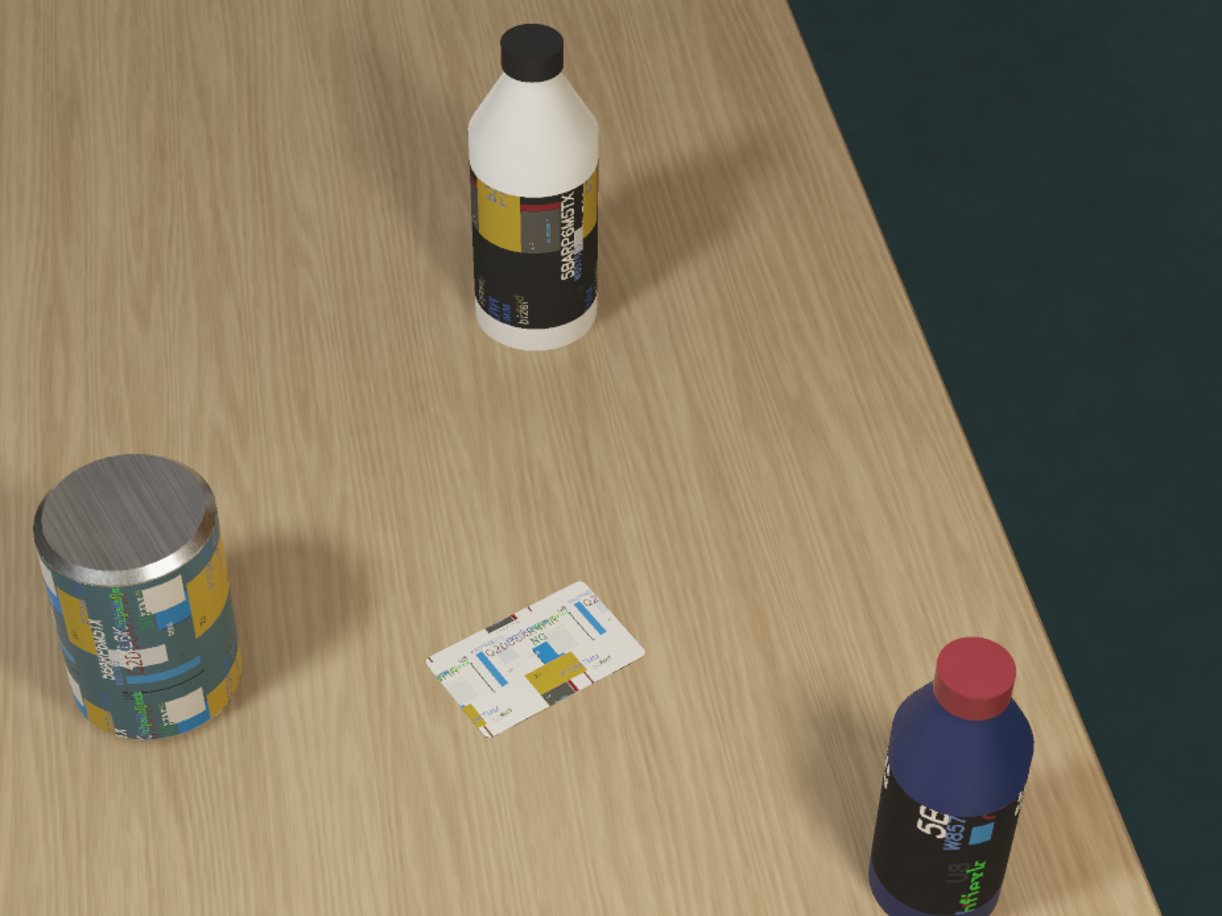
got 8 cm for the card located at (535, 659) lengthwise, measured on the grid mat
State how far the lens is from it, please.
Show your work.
Actual size = 8.0 cm (your figure)
Opposite edges: (456, 700), (613, 616)
Size in the image = sqrt((613 - 456)^2 + (700 - 616)^2) = 178 px
Focal length: about 2240 px
Depth = focal length * actual size / size in the image = 2240 * 8.0 / 178 = 100.7 cm
